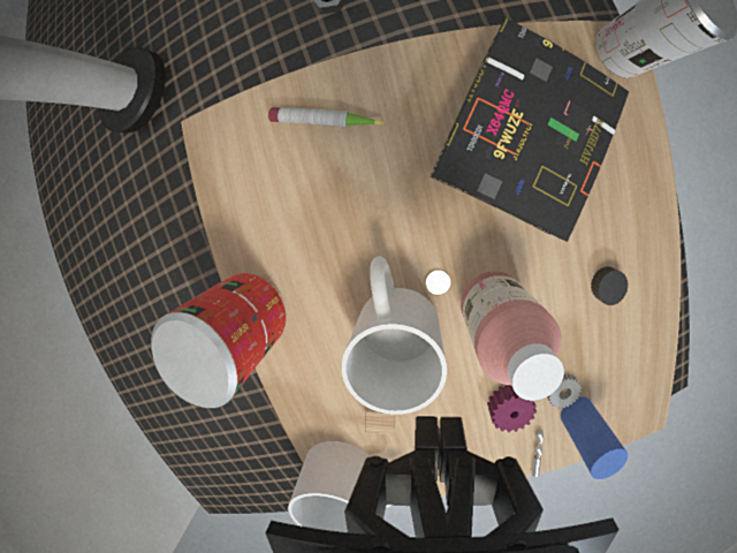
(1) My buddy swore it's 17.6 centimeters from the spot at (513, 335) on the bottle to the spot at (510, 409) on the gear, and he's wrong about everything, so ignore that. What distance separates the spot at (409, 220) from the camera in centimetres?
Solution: 28 centimeters
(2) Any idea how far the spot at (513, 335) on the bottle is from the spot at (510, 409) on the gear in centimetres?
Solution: 14.2 centimeters
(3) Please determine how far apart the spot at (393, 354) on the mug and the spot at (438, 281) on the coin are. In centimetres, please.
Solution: 7.8 centimeters
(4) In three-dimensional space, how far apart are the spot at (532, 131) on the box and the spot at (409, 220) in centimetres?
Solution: 11.9 centimeters
